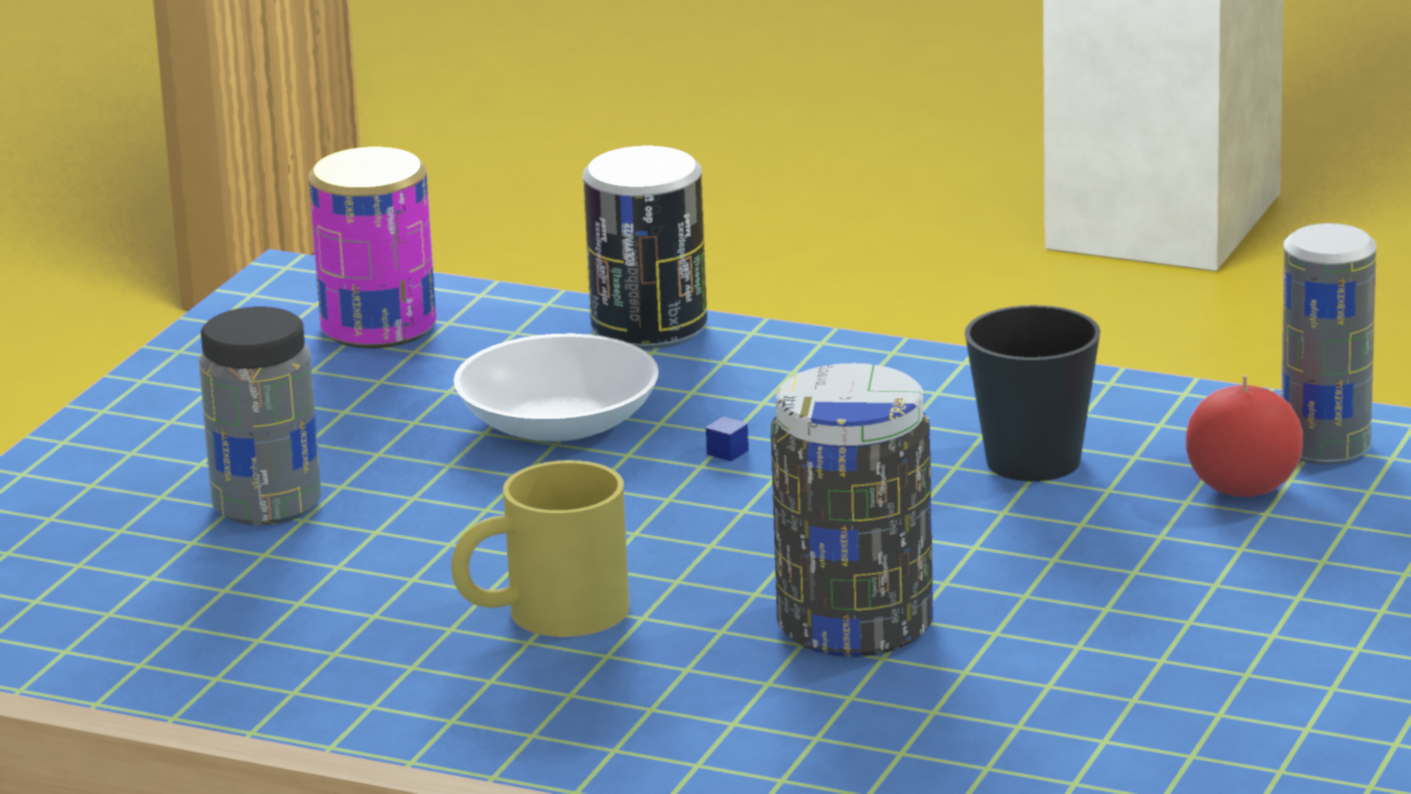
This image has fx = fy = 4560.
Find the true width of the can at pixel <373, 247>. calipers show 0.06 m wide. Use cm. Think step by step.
Physical size = 6.0 cm (your figure)
Answer: 6.0 cm
